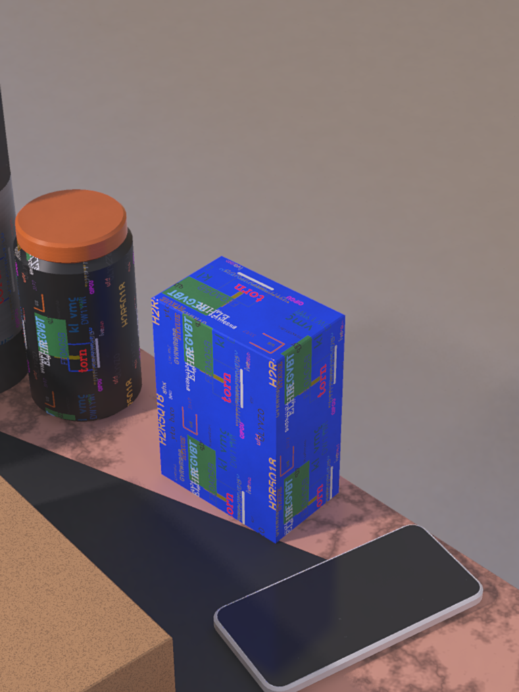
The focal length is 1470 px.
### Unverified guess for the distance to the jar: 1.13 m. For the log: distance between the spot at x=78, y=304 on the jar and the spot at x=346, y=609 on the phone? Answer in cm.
about 26.4 cm

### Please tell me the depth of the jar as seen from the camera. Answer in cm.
about 95.4 cm

